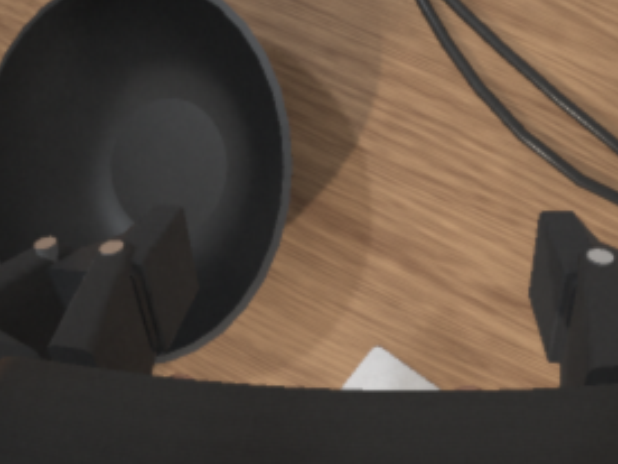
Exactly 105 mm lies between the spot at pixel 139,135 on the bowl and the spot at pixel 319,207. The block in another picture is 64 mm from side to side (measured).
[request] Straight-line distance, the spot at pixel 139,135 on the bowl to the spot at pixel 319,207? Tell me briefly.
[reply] 105 mm
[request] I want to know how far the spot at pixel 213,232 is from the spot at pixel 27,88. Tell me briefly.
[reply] I get 125 mm.
